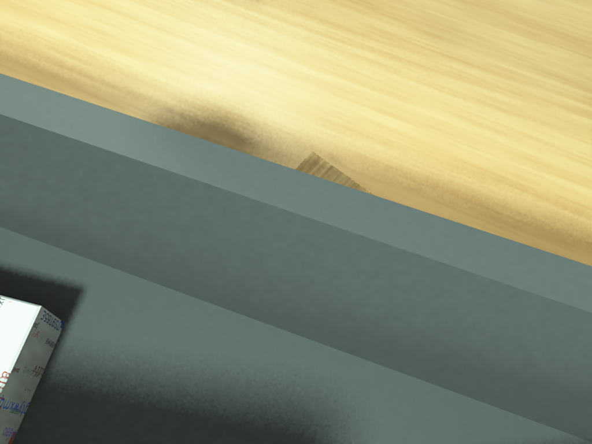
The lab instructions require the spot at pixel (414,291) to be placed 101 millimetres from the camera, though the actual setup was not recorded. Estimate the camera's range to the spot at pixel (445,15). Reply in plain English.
The camera is 323 millimetres from the spot at pixel (445,15).
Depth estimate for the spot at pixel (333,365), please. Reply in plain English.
232 millimetres or so.
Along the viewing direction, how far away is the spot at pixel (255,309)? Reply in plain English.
Depth: 223 millimetres.
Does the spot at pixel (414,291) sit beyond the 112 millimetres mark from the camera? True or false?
true
